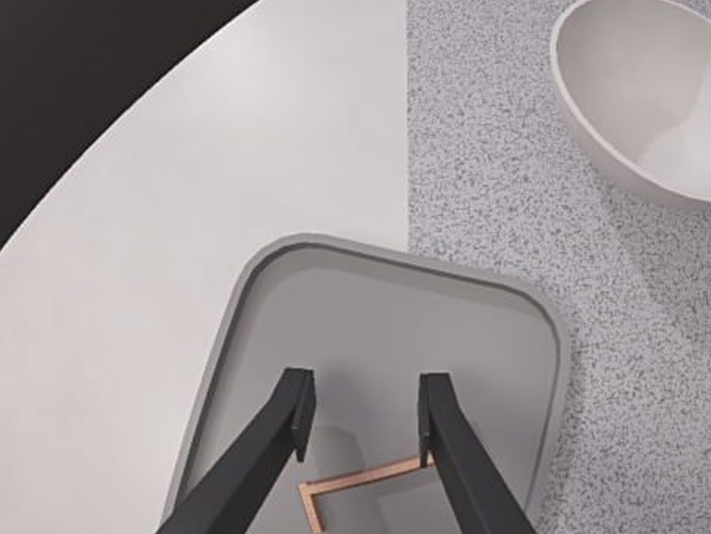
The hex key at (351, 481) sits 169mm from the camera.
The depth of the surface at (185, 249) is 226mm.
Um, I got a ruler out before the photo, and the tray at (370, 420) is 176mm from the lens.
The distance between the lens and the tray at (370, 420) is 176mm.
